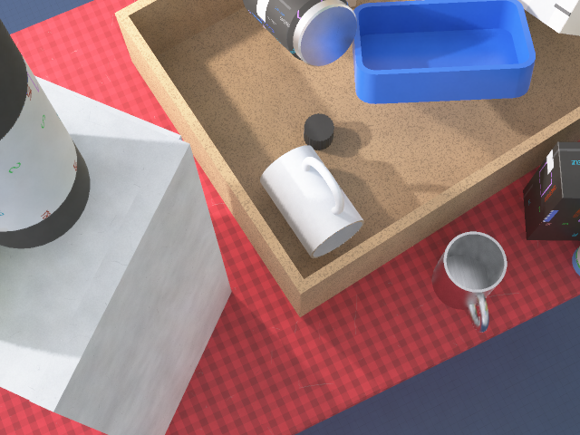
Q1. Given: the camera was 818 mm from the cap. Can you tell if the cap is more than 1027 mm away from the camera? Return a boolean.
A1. false

